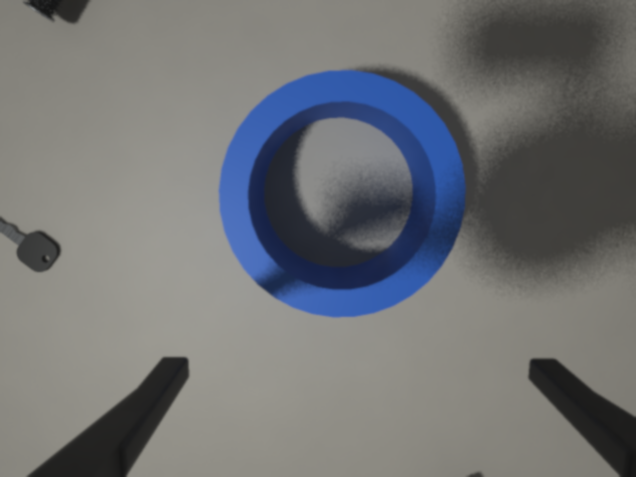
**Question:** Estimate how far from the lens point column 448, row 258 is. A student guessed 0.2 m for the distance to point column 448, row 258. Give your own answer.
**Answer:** The camera sees point column 448, row 258 at a depth of 0.23 m.

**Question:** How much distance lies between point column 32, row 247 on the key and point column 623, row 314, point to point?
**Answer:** As the crow flies, point column 32, row 247 on the key to point column 623, row 314 is 0.311 m.

